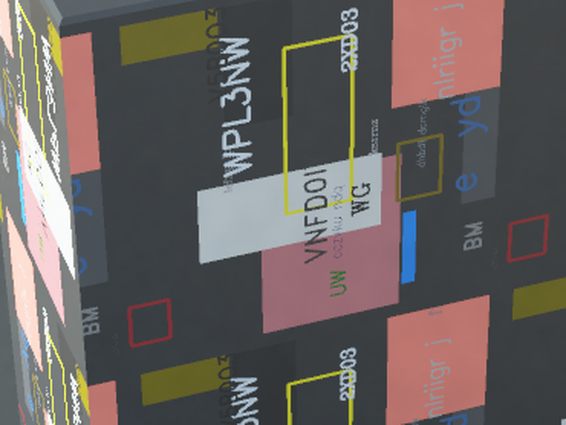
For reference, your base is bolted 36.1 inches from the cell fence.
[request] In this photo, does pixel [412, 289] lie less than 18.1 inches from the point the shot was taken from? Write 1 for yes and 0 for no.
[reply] 1
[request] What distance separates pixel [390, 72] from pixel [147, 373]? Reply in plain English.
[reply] The segment joining pixel [390, 72] and pixel [147, 373] has a length of 2.4 inches.
